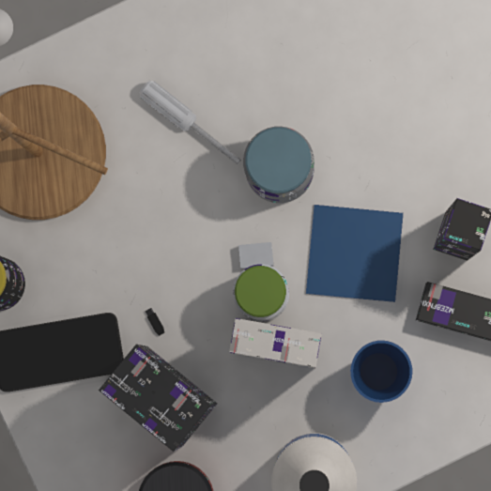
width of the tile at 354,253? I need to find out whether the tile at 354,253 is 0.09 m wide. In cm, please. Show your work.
Distance from the camera ≈ 240.8 cm
Opposite edges: (309, 249), (398, 257)
Span in pixels = √((398 − 309)² + (257 − 249)²) = 89 px
Focal length ≈ 2110 px
True span = distance from the camera × span in pixels ÷ focal length = 240.8 × 89 ÷ 2110 = 10.2 cm
